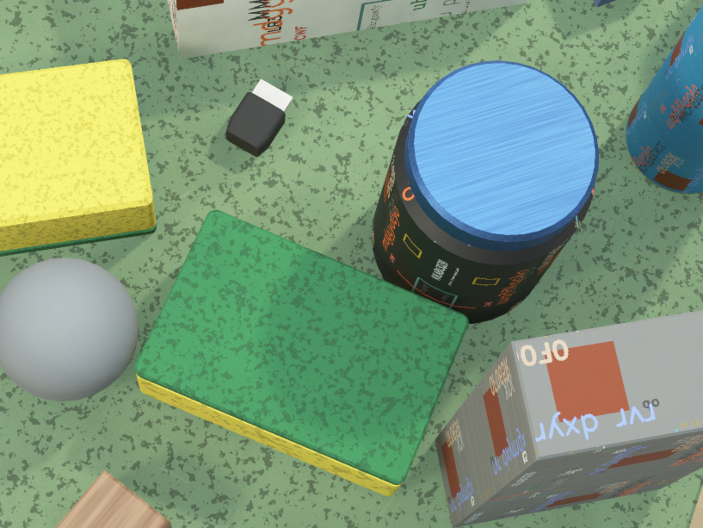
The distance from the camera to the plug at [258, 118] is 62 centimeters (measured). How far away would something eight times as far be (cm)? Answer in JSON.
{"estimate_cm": 496}
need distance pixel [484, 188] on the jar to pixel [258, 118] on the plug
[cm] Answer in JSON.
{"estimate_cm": 14}
